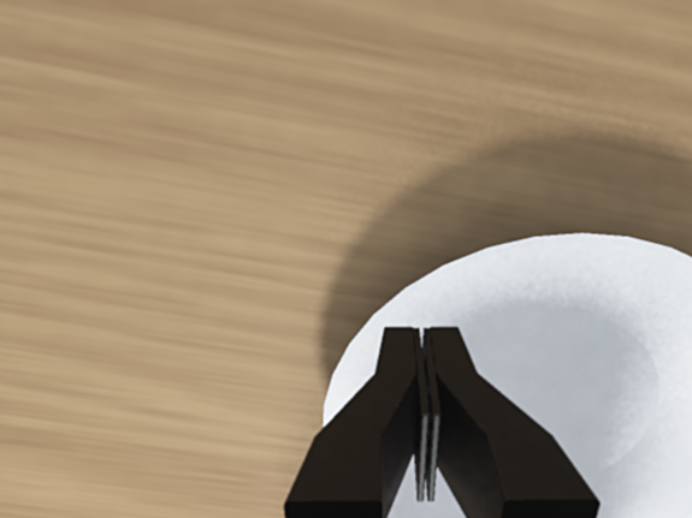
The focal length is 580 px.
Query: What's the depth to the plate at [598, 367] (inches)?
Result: 8 inches
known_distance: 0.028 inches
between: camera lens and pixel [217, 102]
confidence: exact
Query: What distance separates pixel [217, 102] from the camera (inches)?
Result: That 0.028 inches doesn't fit this picture. I'd estimate 6.7 inches.
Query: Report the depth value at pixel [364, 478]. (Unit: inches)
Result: 3.5 inches
